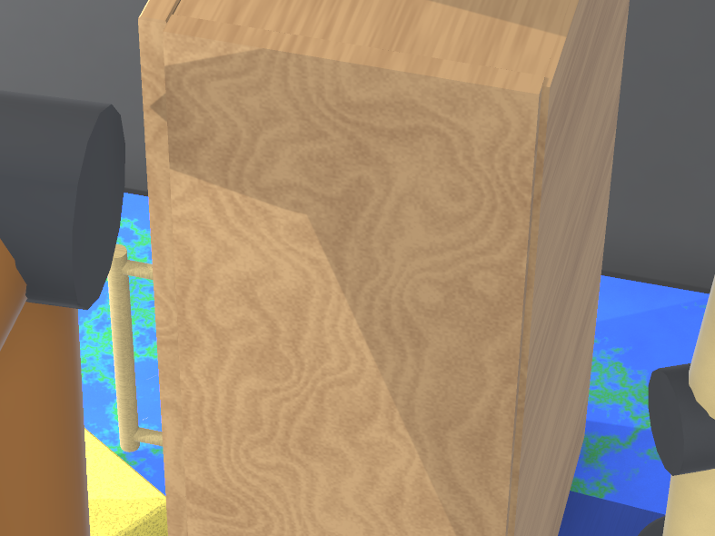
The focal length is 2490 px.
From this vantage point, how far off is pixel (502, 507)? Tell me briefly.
Maybe 1283 mm.

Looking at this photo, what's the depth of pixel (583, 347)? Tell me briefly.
1511 mm, roughly.

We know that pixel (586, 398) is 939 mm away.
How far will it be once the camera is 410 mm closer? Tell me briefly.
Going by the figure you gave, it's 529 mm.

